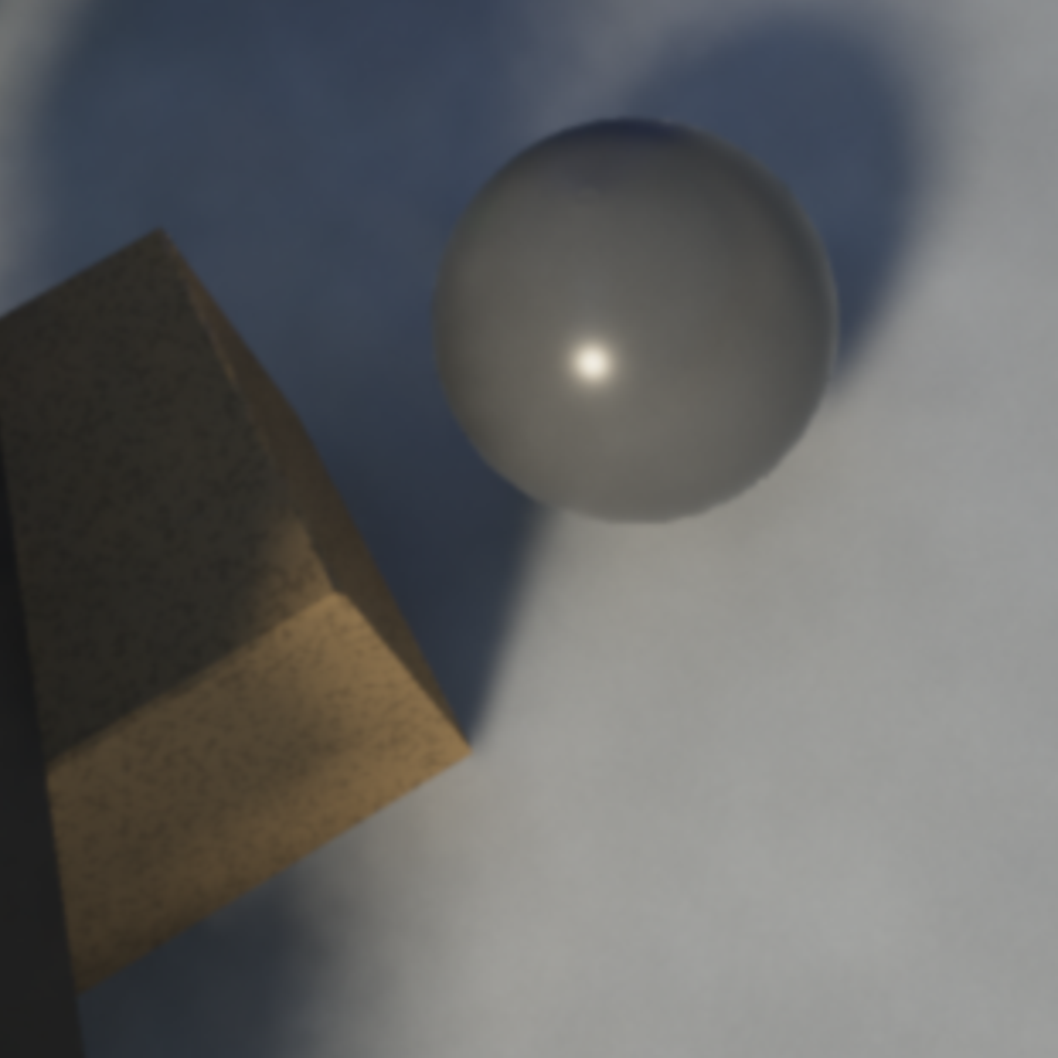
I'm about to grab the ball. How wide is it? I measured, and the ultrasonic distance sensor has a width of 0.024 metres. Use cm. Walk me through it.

Distance from the camera ≈ 23.1 cm
Opposite edges: (489, 466), (778, 177)
Size in the image = √((778 − 489)² + (466 − 177)²) = 409 px
Focal length ≈ 1740 px
Actual size = distance from the camera × size in the image ÷ focal length = 23.1 × 409 ÷ 1740 = 5.4 cm
